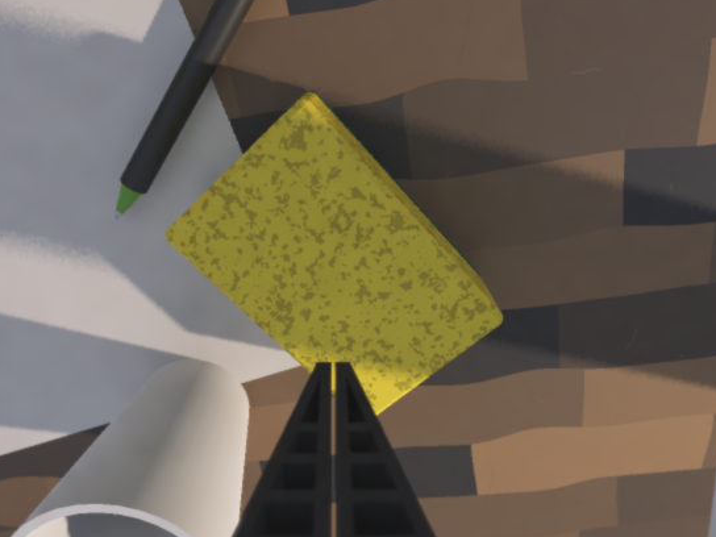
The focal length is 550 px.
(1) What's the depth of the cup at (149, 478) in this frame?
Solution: Depth: 6.3 inches.
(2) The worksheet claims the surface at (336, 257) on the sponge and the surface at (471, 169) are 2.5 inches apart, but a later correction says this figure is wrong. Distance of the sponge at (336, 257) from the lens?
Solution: I'd say 7 inches.
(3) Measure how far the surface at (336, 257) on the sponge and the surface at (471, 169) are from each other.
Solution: Roughly 2.7 inches.
